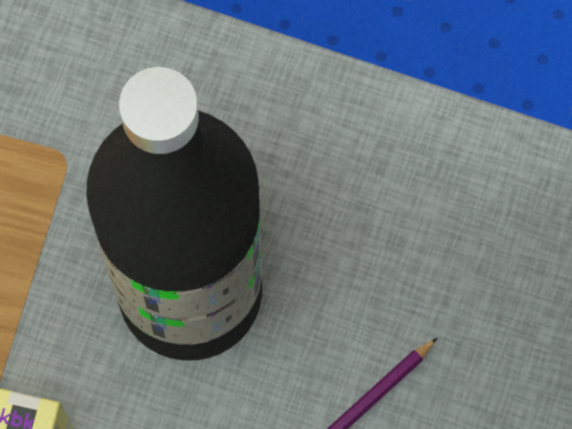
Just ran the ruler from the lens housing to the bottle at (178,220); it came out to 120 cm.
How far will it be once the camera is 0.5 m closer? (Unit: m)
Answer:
0.7 m
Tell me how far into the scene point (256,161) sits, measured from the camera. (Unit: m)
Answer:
1.522 m
